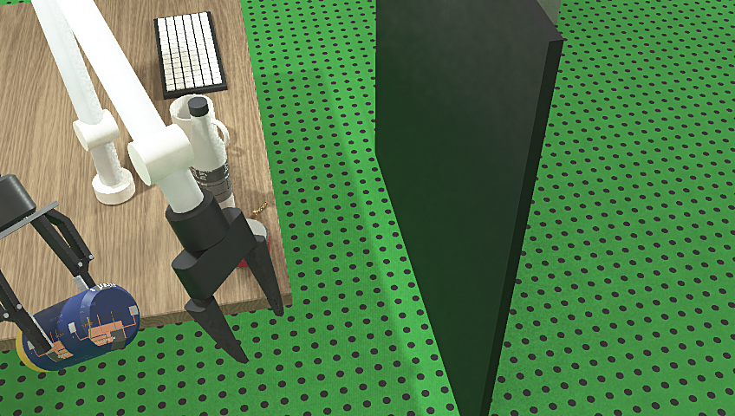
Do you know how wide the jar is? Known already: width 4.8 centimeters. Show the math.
Physical span = 4.8 cm (as stated)
So the width is 4.8 cm.
